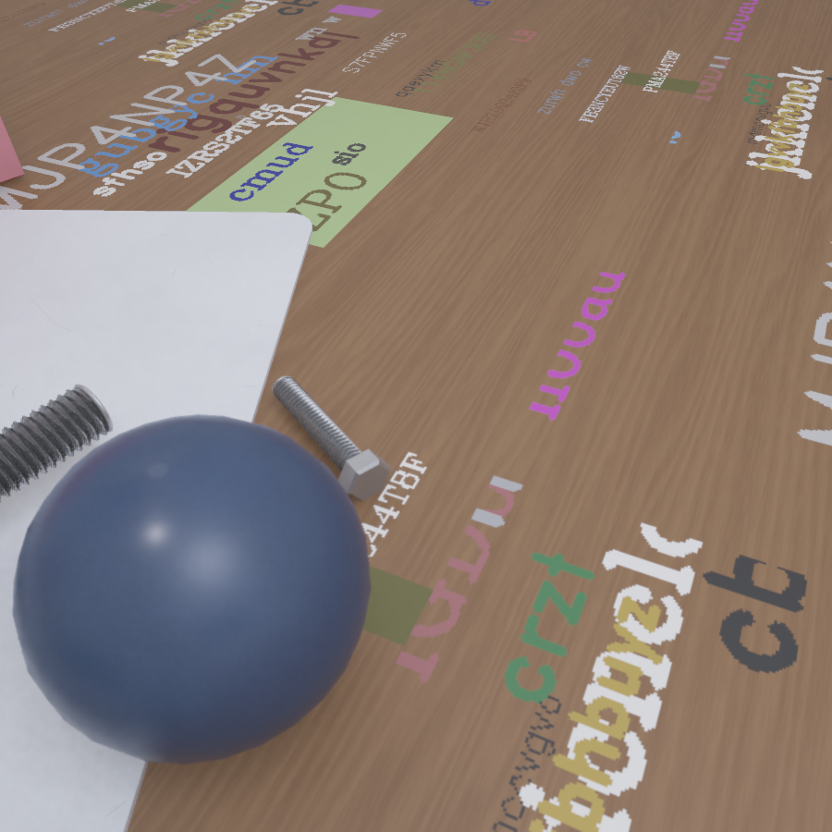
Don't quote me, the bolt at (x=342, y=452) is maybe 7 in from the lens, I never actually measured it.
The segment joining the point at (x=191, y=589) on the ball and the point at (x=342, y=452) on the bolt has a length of 4 in.
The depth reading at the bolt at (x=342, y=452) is 9 in.
